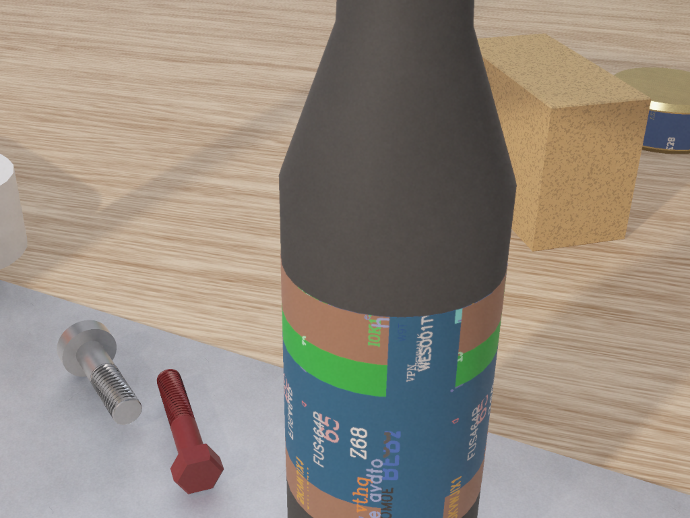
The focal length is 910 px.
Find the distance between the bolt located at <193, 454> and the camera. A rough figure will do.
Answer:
~13 in.
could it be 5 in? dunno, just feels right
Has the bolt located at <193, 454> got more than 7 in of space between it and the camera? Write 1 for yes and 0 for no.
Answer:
1
